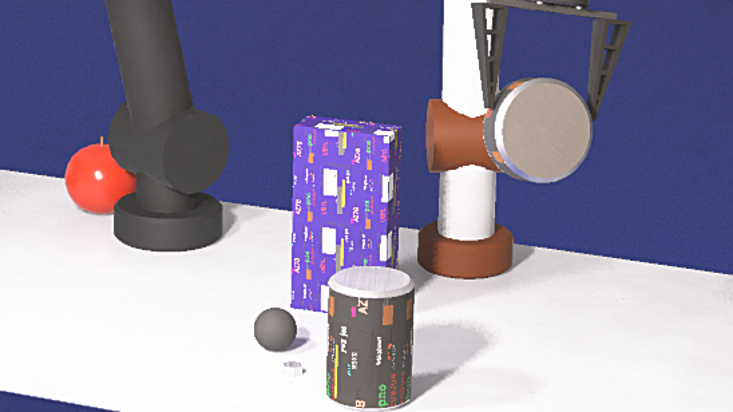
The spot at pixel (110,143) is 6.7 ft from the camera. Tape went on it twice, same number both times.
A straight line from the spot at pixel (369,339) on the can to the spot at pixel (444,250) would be 0.9 ft long.
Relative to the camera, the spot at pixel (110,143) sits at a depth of 6.7 ft.
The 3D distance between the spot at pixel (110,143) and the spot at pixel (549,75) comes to 8.3 ft.
